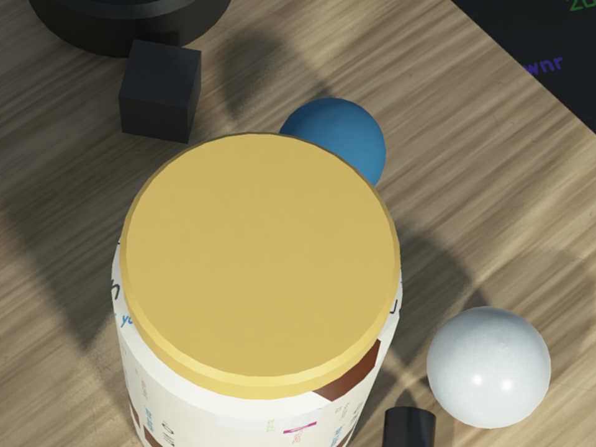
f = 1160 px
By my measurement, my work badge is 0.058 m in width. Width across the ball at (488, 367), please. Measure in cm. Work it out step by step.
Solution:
Distance from the camera ≈ 40.1 cm
Endpoints: (433, 339), (544, 395)
Span in pixels = √((544 − 433)² + (395 − 339)²) = 124 px
Real span = distance from the camera × span in pixels ÷ focal length = 40.1 × 124 ÷ 1160 = 4.3 cm
